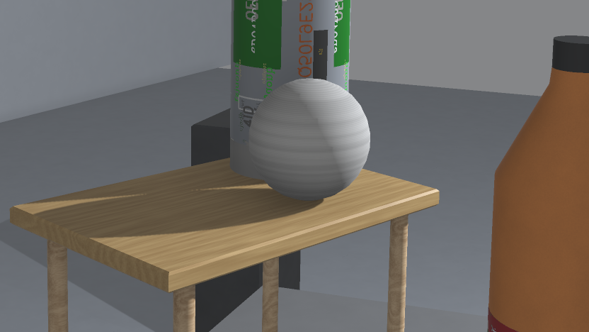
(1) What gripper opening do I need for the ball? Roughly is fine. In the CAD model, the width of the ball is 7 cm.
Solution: 7 cm.
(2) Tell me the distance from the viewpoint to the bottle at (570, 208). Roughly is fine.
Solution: 77 cm.
